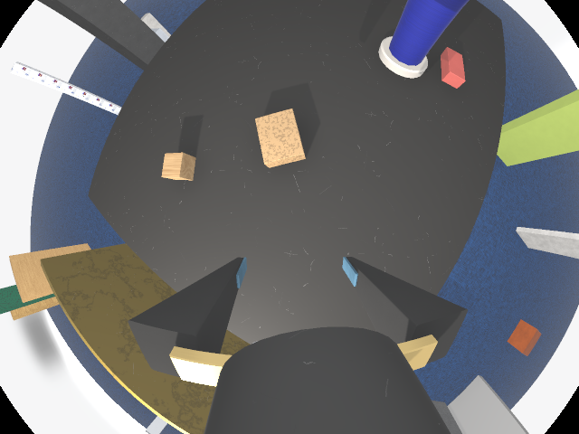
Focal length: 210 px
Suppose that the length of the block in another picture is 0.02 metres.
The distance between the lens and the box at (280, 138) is 0.262 metres.
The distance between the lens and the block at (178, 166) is 0.275 metres.
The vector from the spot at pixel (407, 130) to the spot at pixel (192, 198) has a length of 0.358 metres.
